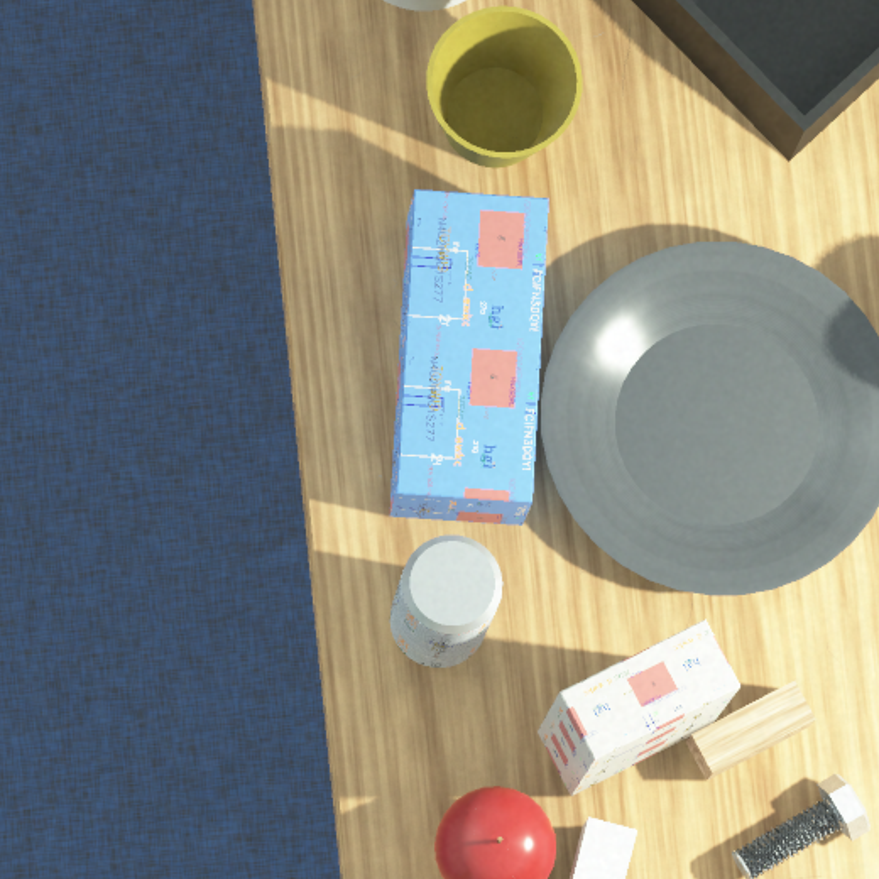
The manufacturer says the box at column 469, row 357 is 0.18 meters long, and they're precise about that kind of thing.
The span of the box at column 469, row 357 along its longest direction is 0.18 meters.
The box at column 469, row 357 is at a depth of 3.45 meters.
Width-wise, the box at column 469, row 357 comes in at 0.08 meters.
